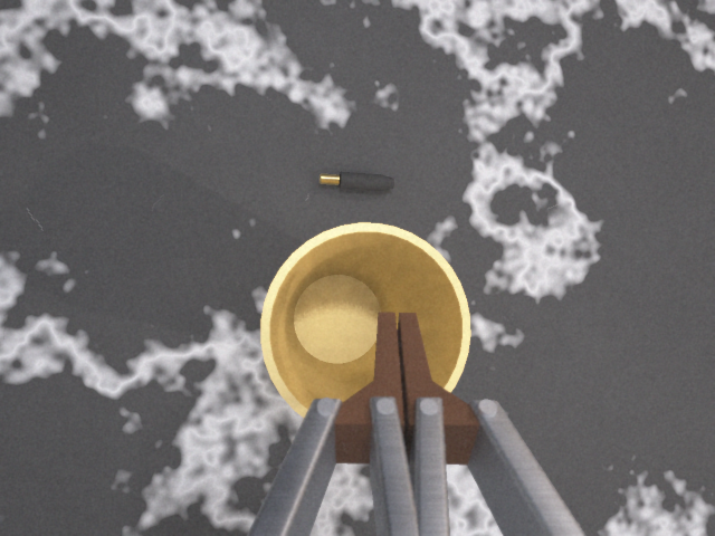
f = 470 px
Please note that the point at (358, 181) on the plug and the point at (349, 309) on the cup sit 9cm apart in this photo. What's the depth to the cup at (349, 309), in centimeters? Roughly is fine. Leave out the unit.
33
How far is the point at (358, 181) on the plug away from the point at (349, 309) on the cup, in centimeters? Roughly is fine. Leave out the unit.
9
